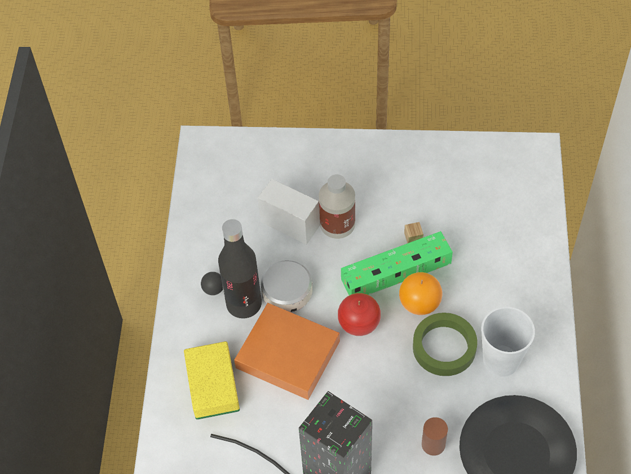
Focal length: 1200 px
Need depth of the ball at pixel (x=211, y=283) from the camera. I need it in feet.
It's about 6.5 ft away.
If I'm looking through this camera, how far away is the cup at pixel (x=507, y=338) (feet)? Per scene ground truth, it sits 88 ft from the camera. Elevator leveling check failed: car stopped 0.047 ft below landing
I think there's been a mix-up: it looks like 6.4 ft, not 88 ft.
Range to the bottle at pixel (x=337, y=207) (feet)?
6.6 ft.
